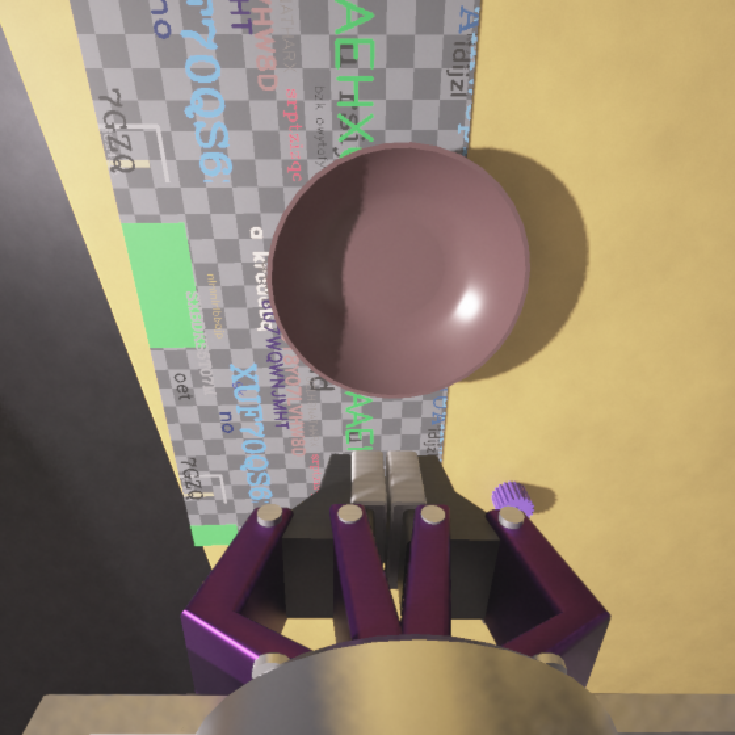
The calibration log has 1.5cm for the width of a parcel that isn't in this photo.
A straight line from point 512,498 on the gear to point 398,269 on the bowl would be 22.6cm long.
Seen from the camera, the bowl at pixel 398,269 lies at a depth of 34.3cm.
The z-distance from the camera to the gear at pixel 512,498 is 42.6cm.
